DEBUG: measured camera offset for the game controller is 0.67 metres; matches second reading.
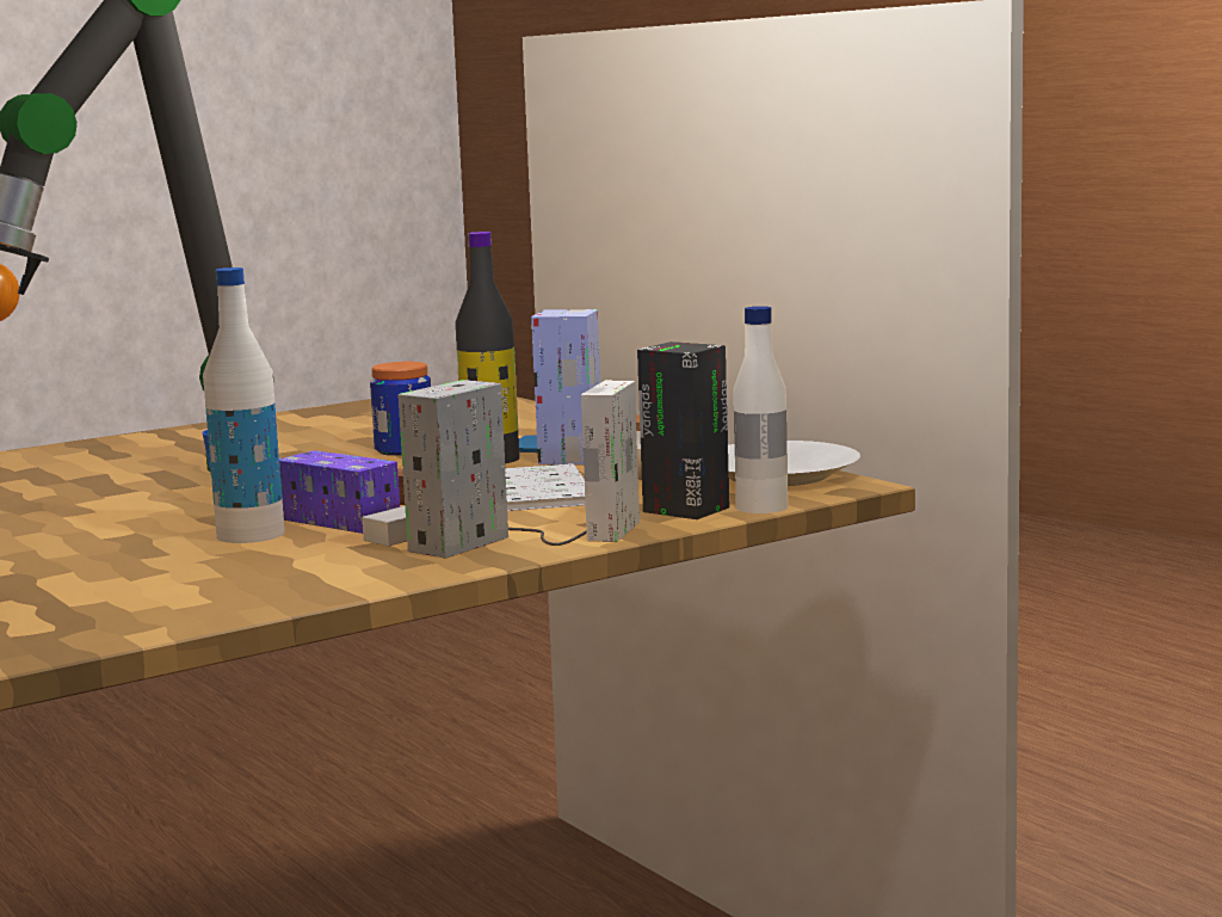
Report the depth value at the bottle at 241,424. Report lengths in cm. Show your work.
Real size ≈ 30.4 cm
Endpoints: (229, 267), (251, 542)
Size in the image = √((251 - 229)² + (542 - 267)²) = 276 px
Focal length ≈ 1820 px
Depth = focal length · real size / size in the image = 1820 · 30.4 / 276 = 200.5 cm
